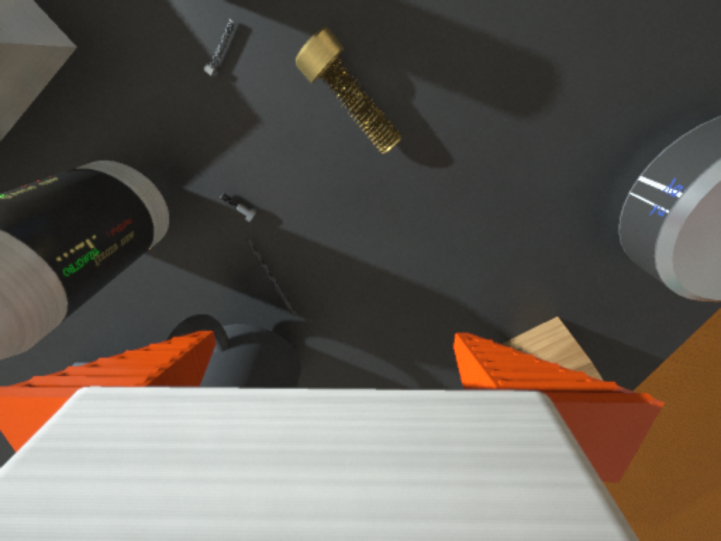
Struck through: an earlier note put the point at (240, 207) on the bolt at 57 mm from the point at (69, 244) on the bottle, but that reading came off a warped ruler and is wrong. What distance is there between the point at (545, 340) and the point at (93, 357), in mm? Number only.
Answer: 310
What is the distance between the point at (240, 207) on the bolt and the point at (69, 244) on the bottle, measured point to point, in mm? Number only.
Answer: 71
